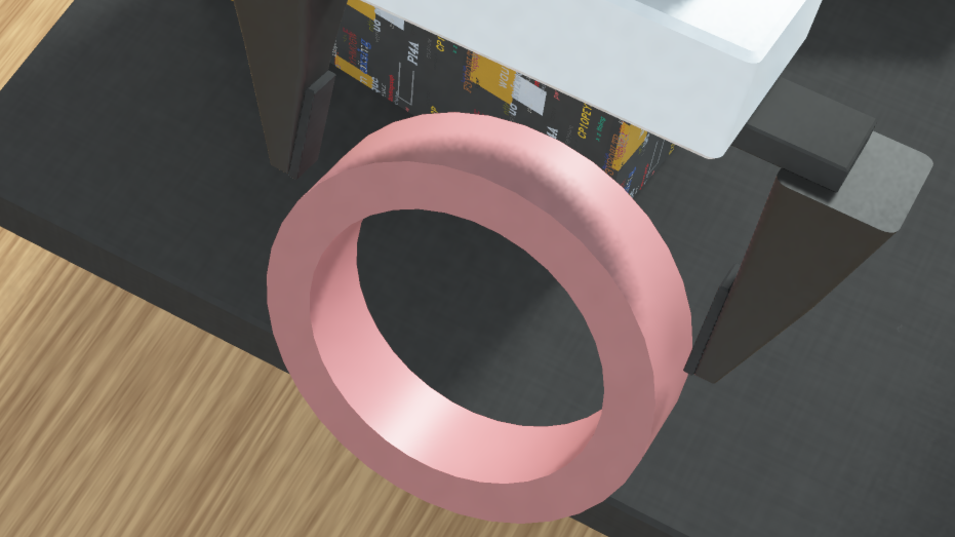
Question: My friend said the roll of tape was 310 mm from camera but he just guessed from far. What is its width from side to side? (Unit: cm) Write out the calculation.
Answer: Depth ~ 40.4 cm
Opposite edges: (305, 194), (656, 435)
Apparent size = sqrt((656 - 305)**2 + (435 - 194)**2) = 426 px
Focal length ~ 1780 px
Real size = depth * apparent size / focal length = 40.4 * 426 / 1780 = 9.7 cm
